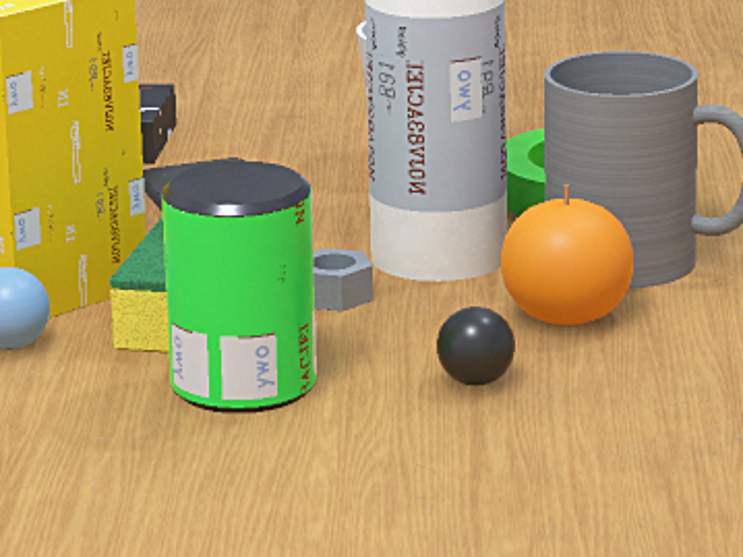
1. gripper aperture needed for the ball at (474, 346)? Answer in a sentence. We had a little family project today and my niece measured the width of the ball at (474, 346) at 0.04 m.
The stated value is 0.04 m.
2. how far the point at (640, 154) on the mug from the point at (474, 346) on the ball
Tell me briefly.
Straight line: 0.19 m.
